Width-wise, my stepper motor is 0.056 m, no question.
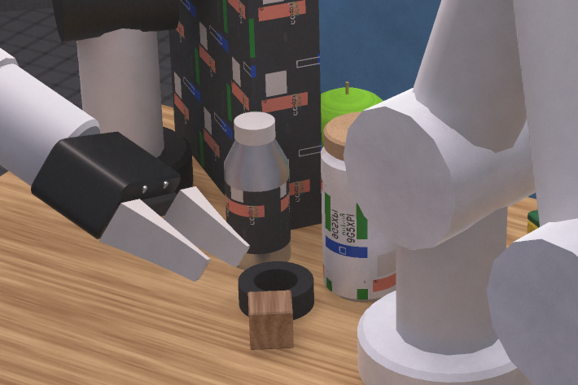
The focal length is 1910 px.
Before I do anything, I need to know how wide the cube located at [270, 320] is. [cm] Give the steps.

Depth ~ 132.4 cm
Edges: (249, 320), (293, 319)
Span in pixels = sqrt((293 - 249)**2 + (320 - 319)**2) = 44 px
Actual span = depth * span in pixels / focal length = 132.4 * 44 / 1910 = 3.1 cm
